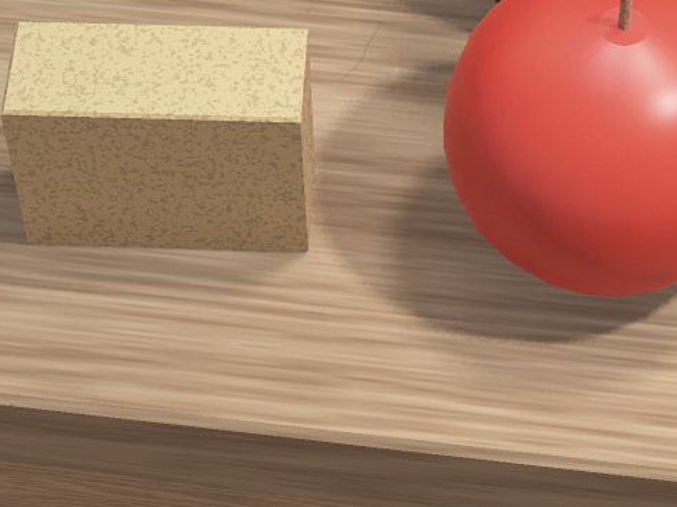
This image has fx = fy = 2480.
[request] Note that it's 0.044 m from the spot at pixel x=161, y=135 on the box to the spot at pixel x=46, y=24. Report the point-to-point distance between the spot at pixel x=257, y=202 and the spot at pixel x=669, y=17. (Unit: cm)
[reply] 11.8
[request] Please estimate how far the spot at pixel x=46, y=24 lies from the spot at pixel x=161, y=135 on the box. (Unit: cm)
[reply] 4.4
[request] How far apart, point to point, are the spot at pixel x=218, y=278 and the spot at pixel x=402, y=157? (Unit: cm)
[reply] 6.3
